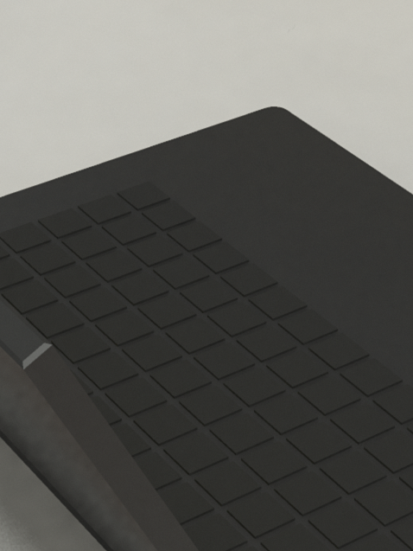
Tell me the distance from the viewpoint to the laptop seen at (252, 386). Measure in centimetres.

67.2cm

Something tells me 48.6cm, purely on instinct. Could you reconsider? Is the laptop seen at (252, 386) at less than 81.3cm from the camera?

Yes

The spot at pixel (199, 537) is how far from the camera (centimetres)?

60.5cm

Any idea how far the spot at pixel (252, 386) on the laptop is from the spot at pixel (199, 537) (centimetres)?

8.2cm

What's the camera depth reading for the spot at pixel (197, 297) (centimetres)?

71.8cm

